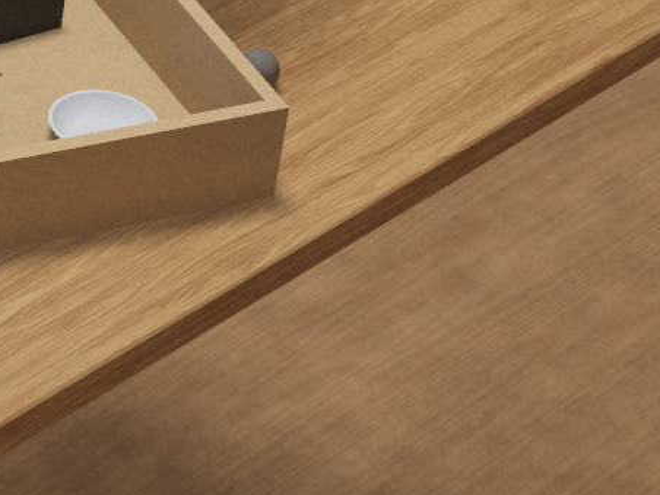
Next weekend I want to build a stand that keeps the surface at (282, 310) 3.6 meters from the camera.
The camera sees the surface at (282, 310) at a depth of 4.3 meters.
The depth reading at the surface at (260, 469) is 4.1 meters.
